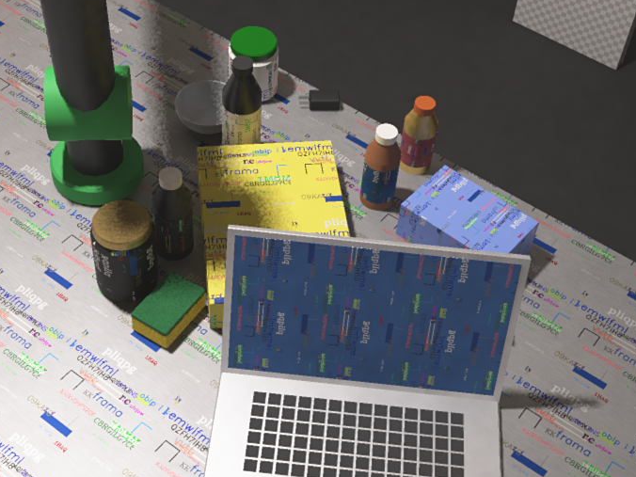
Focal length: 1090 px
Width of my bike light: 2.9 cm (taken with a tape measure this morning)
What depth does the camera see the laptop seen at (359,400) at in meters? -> 1.37
